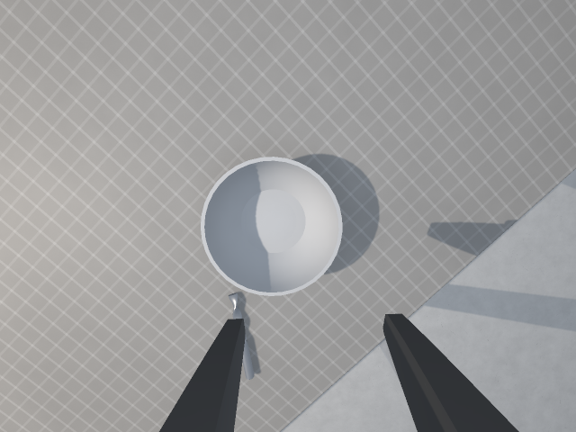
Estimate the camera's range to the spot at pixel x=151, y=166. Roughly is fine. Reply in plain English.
Roughly 0.23m from the viewpoint.
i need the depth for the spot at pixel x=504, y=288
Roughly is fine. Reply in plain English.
About 1.08m.
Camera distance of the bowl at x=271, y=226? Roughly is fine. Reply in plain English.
Roughly 0.24m.
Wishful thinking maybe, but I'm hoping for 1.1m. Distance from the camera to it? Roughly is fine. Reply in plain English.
Maybe 0.24m.
